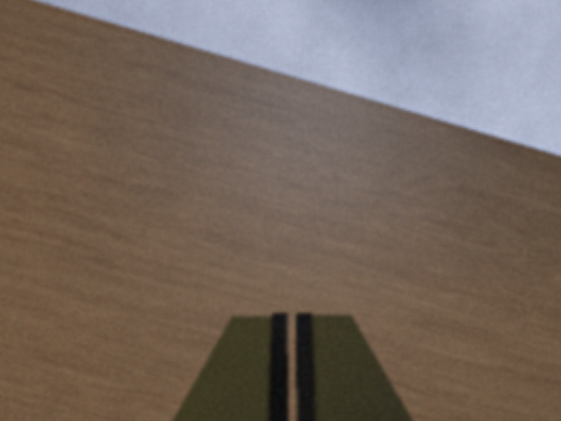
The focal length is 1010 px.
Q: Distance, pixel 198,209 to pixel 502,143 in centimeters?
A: 39.4cm.
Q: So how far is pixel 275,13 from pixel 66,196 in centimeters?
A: 80.1cm.
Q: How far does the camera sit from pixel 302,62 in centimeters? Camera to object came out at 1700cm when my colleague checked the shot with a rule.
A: That 1700cm doesn't fit this picture. I'd estimate 54.9cm.
